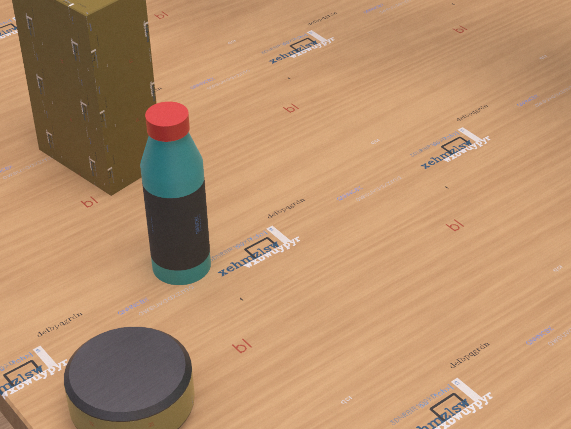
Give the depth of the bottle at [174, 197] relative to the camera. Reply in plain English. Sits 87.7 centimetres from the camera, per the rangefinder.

87.7 centimetres from the camera.

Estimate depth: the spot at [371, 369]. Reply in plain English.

That's 86.1 centimetres.

